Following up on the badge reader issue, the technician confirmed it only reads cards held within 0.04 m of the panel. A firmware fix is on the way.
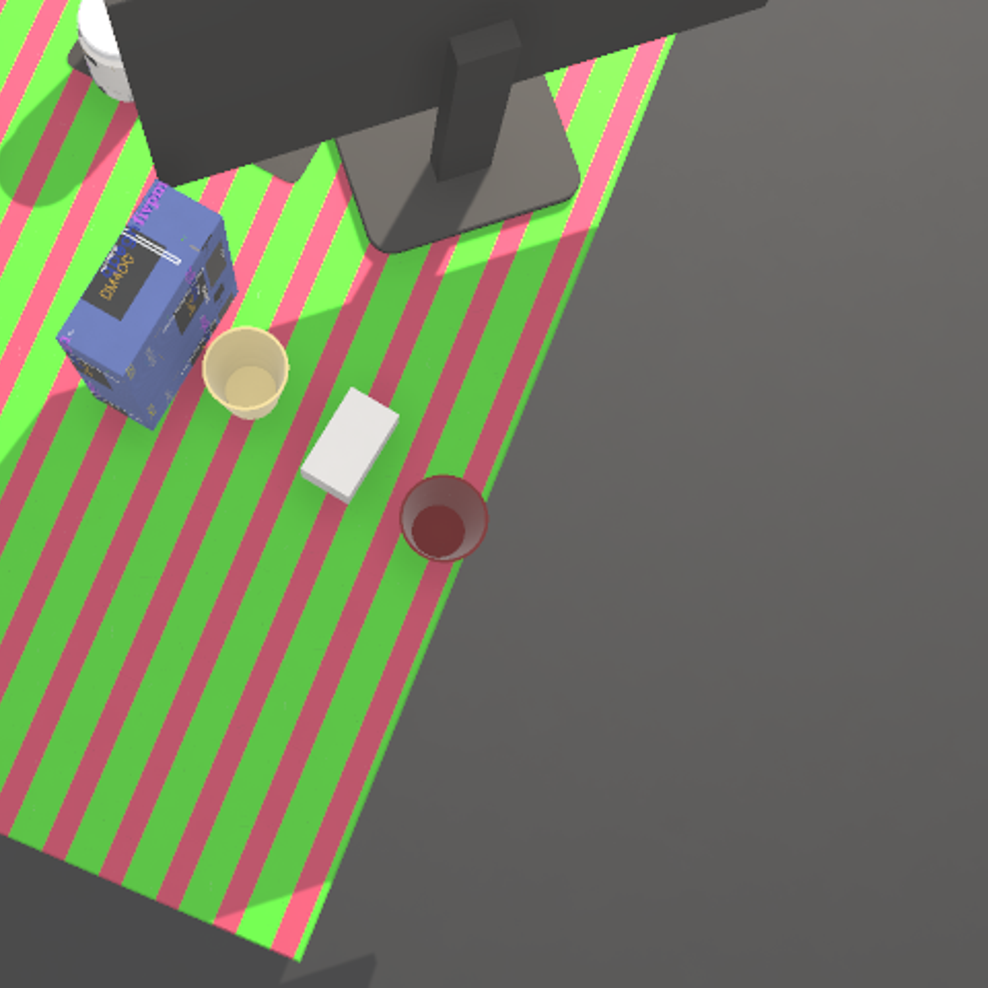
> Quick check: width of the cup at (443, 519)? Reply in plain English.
Edge to edge, the cup at (443, 519) spans 0.08 m.
